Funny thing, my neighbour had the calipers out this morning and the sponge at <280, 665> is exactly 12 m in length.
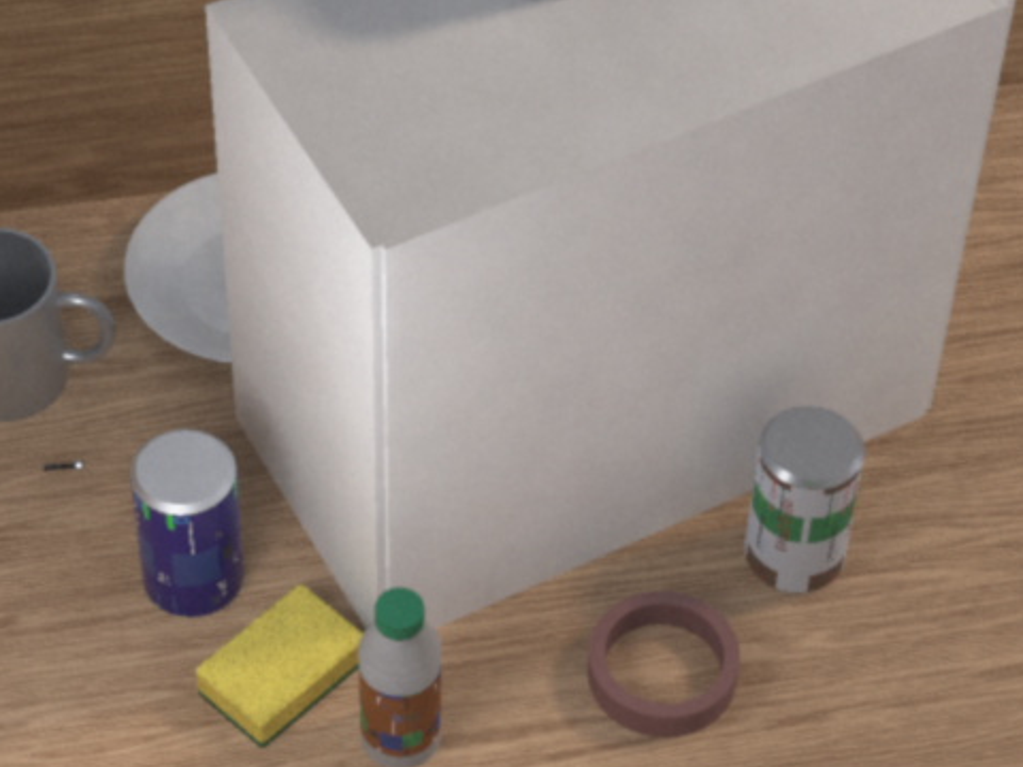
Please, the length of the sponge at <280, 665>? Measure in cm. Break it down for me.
12 m can't be right, so I'll go by the picture.
Depth ≈ 198.1 cm
Edges: (222, 714), (339, 615)
Size in the image = √((339 − 222)² + (714 − 615)²) = 153 px
Focal length ≈ 3140 px
Actual size = depth × size in the image ÷ focal length = 198.1 × 153 ÷ 3140 = 9.7 cm
